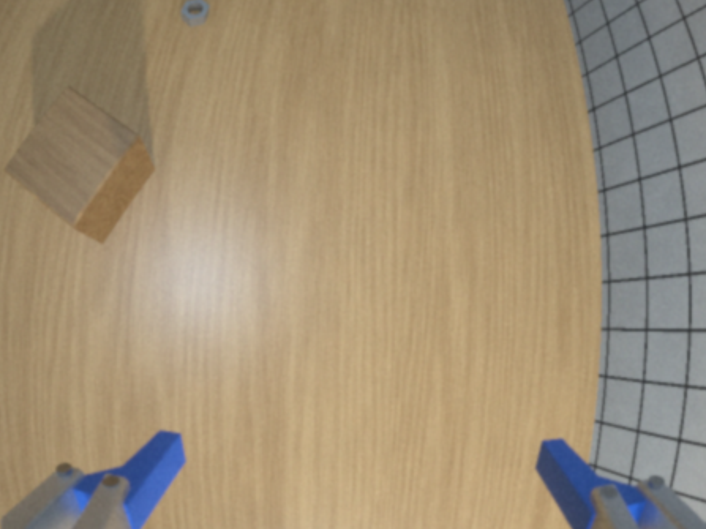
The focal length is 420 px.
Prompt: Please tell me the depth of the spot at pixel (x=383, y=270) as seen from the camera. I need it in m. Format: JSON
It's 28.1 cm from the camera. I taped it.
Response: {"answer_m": 0.281}

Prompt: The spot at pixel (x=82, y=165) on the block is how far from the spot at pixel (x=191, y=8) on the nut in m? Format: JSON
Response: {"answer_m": 0.16}

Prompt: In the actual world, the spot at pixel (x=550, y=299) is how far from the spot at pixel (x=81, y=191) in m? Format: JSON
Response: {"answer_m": 0.345}

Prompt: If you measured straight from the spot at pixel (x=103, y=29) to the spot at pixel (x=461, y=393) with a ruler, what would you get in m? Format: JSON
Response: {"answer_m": 0.384}

